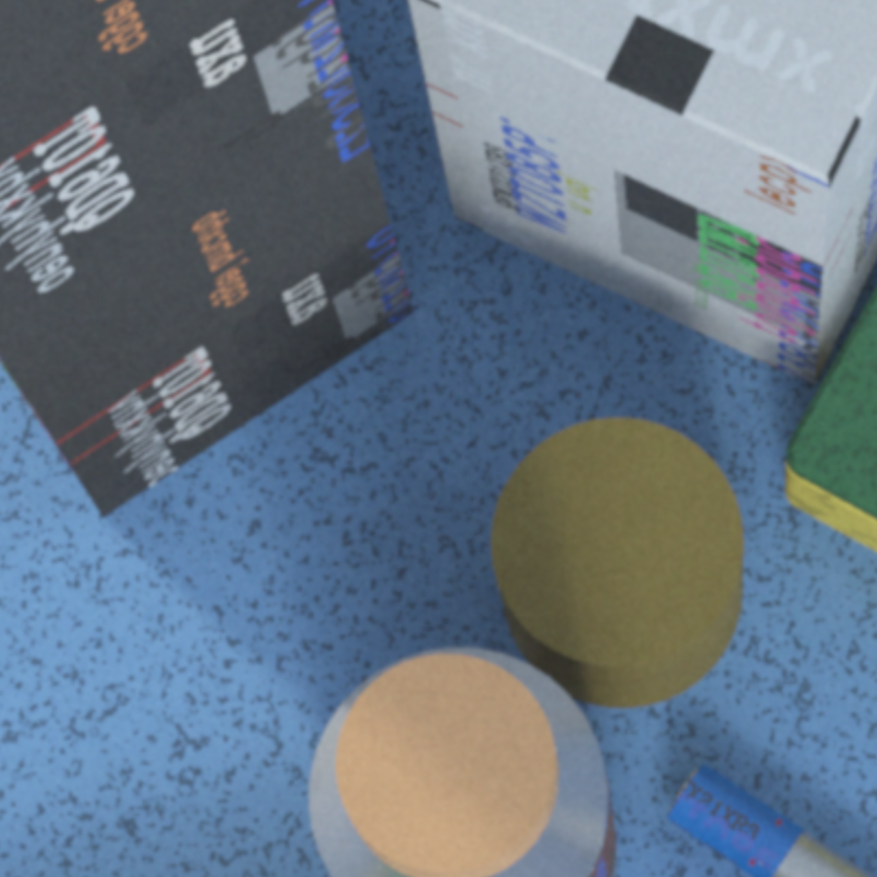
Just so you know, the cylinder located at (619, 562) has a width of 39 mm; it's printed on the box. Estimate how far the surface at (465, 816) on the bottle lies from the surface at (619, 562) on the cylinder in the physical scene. roughly 84 mm
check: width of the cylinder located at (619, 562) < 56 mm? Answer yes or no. yes
